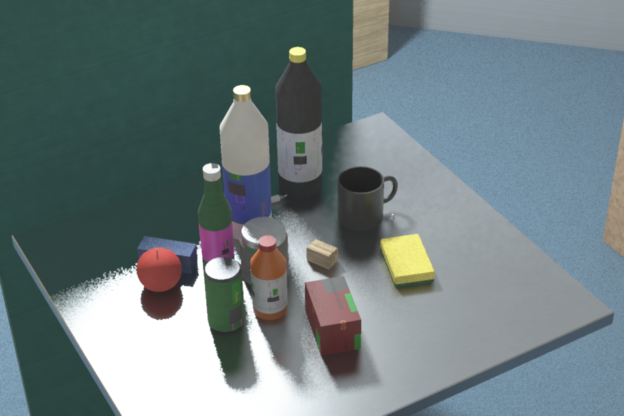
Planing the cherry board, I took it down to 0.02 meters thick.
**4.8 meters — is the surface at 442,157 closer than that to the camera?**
yes

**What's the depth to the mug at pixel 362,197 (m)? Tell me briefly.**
In camera coordinates, the mug at pixel 362,197 has a depth of 2.27 meters.

